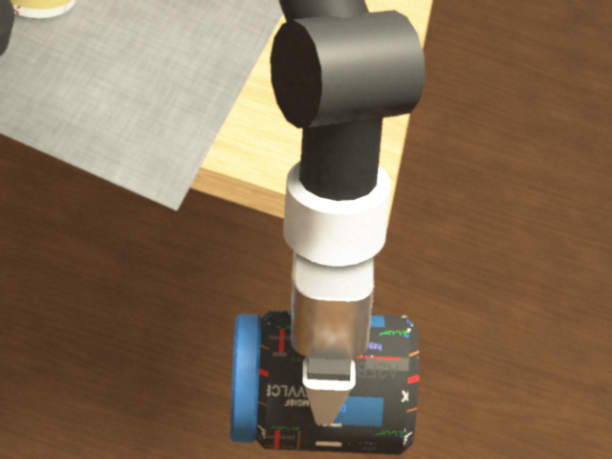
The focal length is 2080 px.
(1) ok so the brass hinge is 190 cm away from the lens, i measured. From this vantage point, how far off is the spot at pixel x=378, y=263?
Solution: 255.7 cm
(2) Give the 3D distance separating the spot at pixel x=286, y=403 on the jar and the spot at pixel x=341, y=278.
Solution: 9.4 cm
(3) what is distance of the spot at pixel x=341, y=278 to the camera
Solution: 111.6 cm
